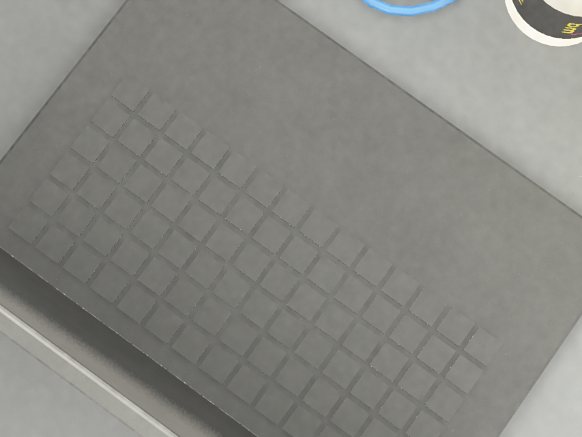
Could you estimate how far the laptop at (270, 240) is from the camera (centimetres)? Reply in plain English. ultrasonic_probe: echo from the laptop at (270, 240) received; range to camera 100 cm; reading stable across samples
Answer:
It's 100cm, as stated.
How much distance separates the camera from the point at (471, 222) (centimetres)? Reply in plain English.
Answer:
The camera is 101cm from the point at (471, 222).
